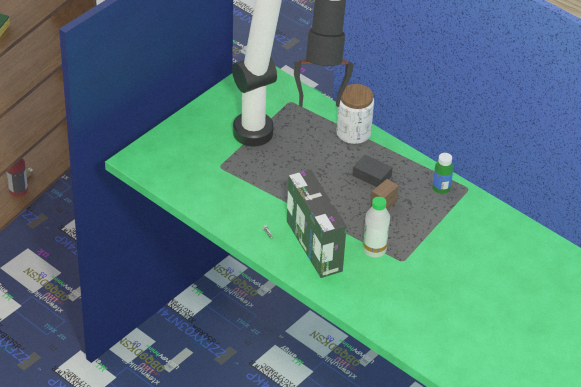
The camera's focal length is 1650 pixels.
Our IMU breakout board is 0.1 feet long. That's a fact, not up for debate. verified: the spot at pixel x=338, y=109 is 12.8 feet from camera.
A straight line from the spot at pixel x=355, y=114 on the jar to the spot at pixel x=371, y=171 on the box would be 0.5 feet long.
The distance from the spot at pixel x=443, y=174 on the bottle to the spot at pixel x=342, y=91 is 1.2 feet.
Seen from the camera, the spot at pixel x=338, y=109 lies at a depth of 12.8 feet.
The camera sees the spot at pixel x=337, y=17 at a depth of 11.4 feet.
